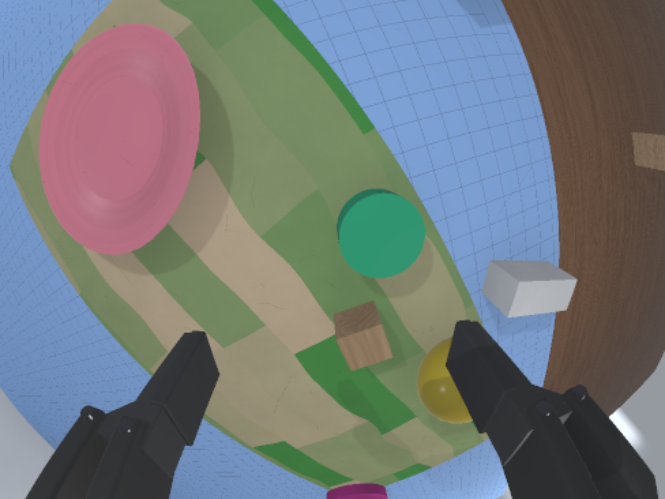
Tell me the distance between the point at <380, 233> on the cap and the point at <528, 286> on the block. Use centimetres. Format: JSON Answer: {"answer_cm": 10.5}
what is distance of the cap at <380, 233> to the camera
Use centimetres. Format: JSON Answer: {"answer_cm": 14.6}
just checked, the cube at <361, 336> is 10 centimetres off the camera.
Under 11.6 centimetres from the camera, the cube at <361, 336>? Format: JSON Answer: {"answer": true}
